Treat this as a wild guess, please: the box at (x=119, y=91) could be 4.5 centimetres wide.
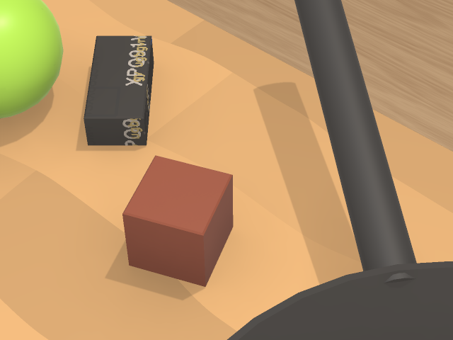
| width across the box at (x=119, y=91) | 3.2 centimetres |
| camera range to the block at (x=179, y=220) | 42.4 centimetres |
